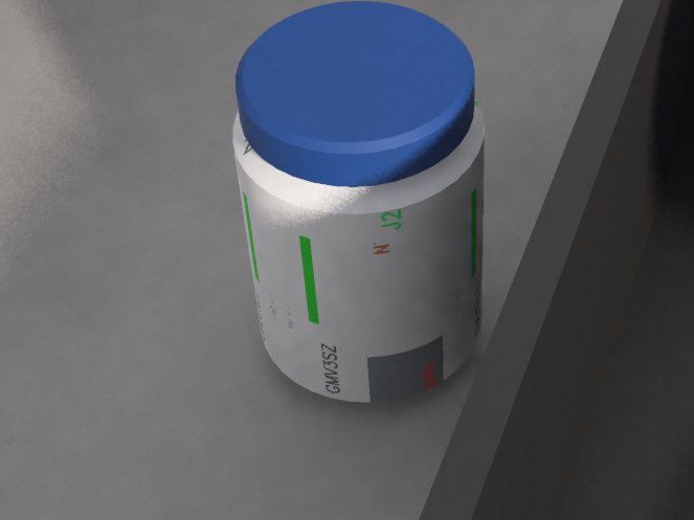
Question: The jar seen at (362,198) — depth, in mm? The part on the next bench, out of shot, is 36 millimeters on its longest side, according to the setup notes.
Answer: 384

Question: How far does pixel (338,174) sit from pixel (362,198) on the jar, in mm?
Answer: 10

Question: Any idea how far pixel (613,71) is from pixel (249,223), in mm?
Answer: 112

